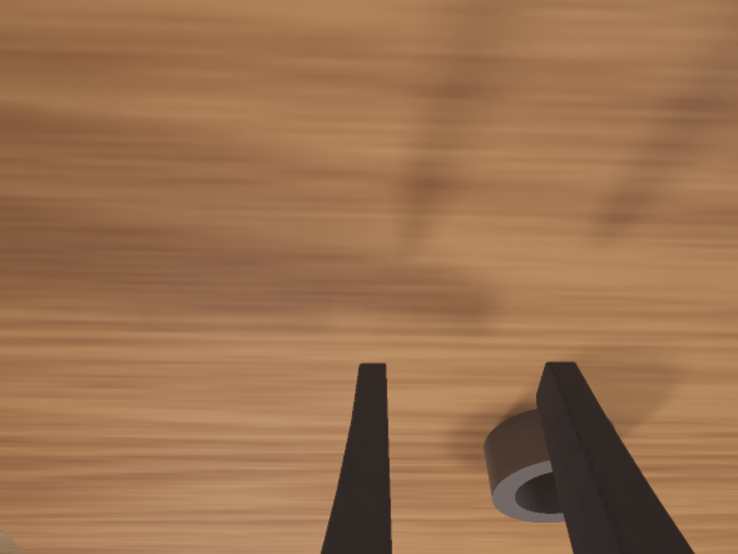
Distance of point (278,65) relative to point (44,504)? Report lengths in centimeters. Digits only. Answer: 21.9
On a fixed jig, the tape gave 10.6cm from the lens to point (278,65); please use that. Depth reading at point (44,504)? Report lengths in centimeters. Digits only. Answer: 23.1
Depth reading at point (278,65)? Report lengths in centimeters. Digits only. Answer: 10.6
